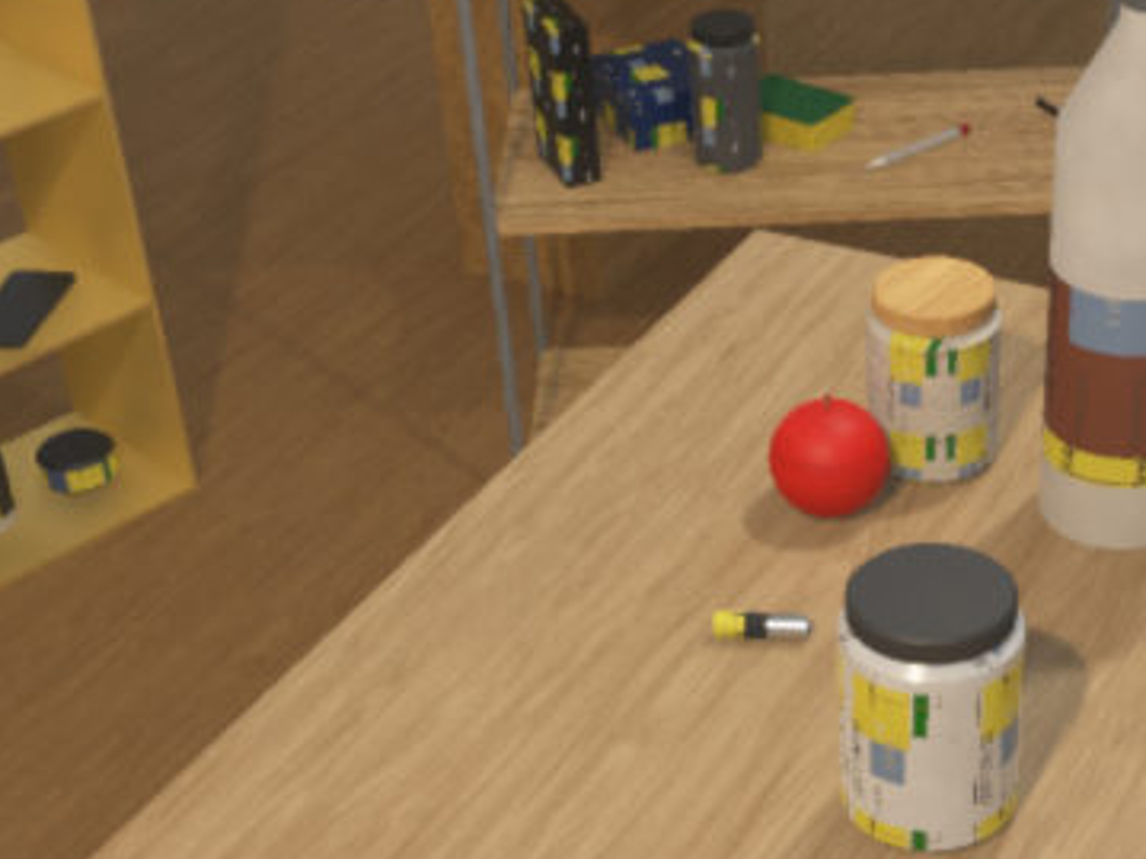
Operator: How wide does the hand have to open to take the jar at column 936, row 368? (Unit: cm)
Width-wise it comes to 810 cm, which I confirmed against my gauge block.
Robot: I think there's been a mix-up: it looks like 7 cm, not 810 cm.
